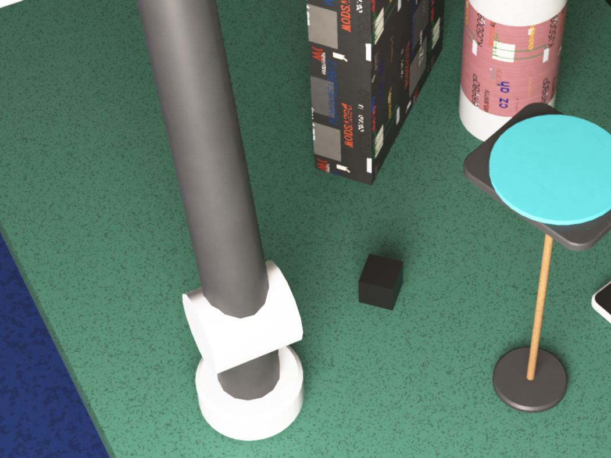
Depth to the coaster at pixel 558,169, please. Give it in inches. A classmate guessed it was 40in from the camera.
It's 44in away.
